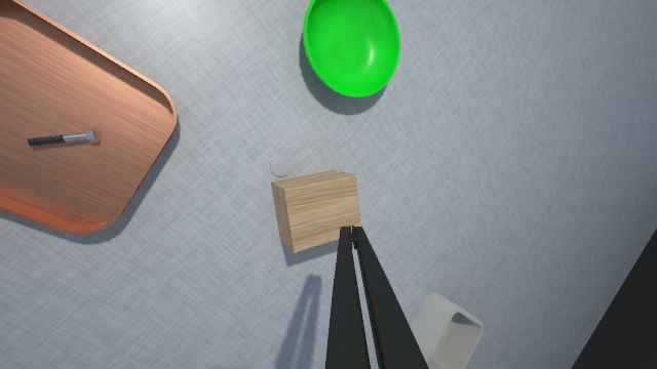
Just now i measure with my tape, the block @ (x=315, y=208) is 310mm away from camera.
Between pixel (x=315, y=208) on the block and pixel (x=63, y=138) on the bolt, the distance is 231mm.
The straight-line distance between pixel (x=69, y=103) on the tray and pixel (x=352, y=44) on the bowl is 294mm.
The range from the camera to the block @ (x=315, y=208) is 310mm.
